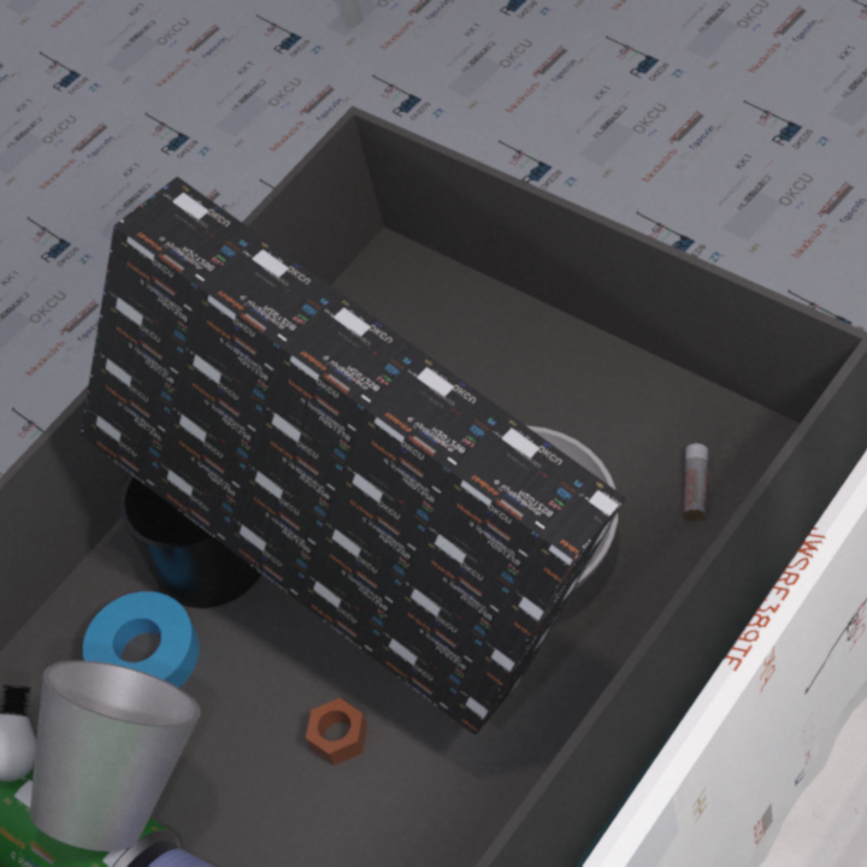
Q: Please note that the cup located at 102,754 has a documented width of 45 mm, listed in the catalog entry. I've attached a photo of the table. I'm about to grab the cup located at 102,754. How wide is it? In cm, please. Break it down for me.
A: True size: about 4.5 cm (from the question)
Answer: 4.5 cm
